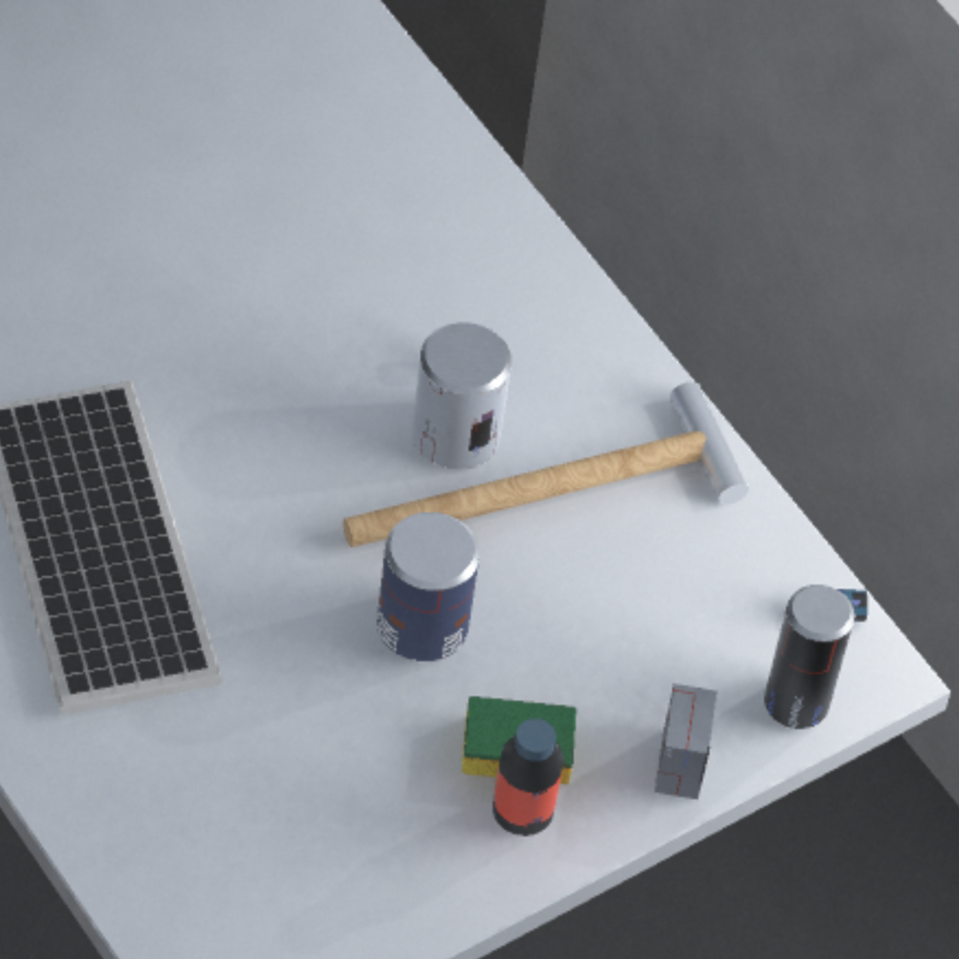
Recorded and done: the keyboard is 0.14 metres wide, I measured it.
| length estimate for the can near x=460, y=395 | 0.13 metres |
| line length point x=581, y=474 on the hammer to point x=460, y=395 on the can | 0.14 metres |
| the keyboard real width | 0.14 metres |
